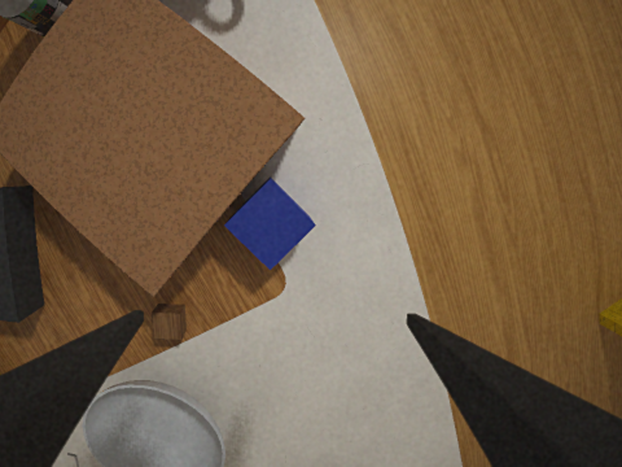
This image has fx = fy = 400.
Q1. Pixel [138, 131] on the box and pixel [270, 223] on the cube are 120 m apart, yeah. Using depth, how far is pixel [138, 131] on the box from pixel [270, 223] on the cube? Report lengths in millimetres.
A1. 120 m can't be right. It looks like about 122 mm.

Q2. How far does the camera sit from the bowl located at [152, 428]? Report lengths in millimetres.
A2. 381 mm

